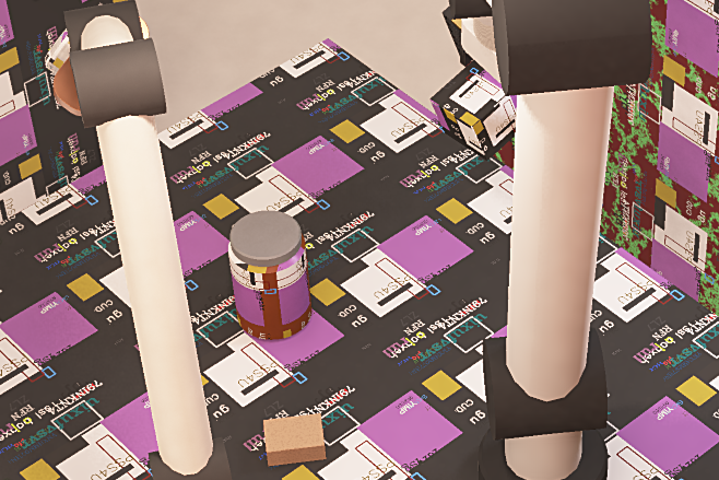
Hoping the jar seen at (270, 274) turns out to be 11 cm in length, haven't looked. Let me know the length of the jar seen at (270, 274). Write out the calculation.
Distance ≈ 239.7 cm
Opposite edges: (263, 211), (276, 340)
Size in pixels = √((276 − 263)² + (340 − 211)²) = 130 px
Focal length ≈ 2130 px
True size = distance × size in pixels / focal length = 239.7 × 130 / 2130 = 14.6 cm
